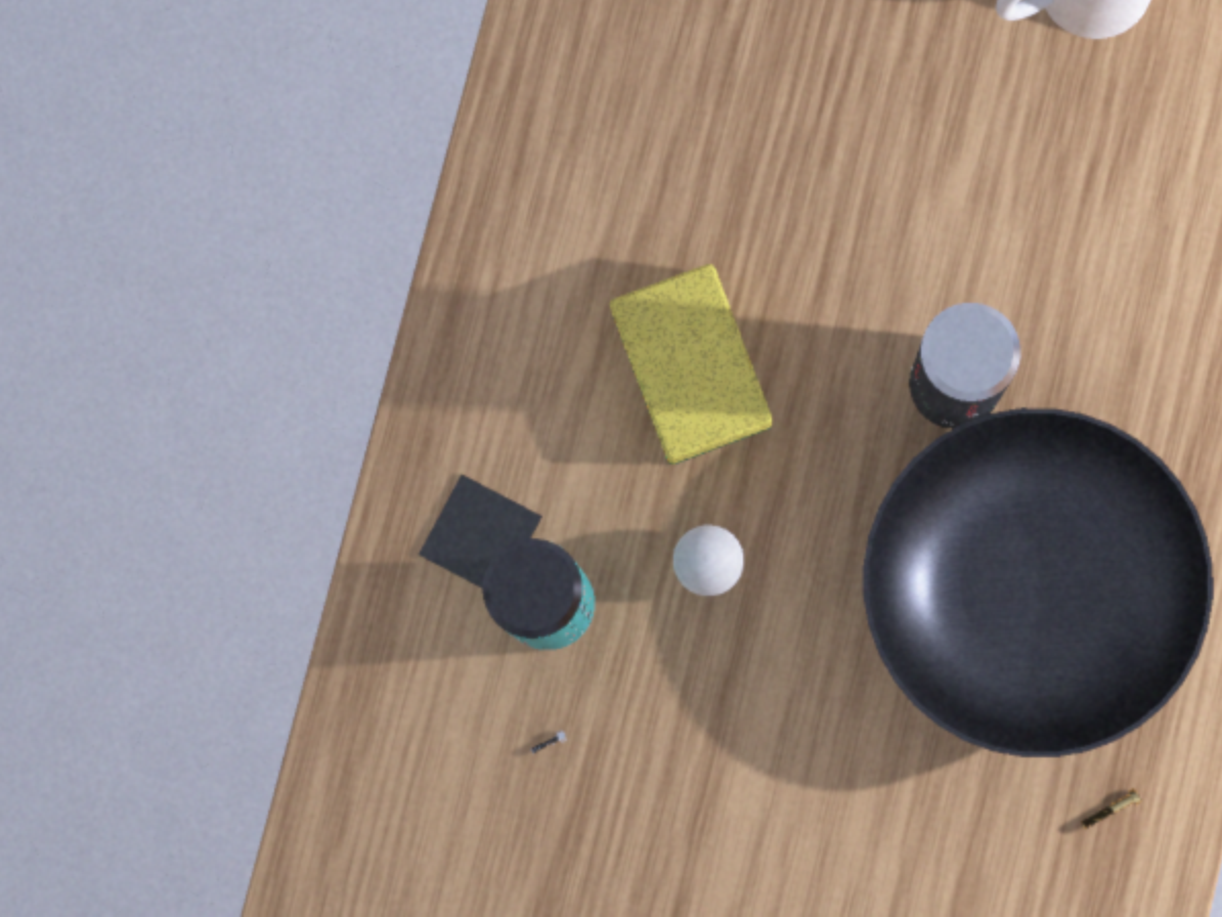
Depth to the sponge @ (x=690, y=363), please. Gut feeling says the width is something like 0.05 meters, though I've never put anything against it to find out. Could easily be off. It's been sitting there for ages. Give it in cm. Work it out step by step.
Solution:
Actual size ~ 6.2 cm
Edges: (640, 383), (743, 344)
Size in the image = sqrt((743 - 640)**2 + (383 - 344)**2) = 110 px
Focal length ~ 3090 px
Distance = focal length * actual size / size in the image = 3090 * 6.2 / 110 = 174.2 cm
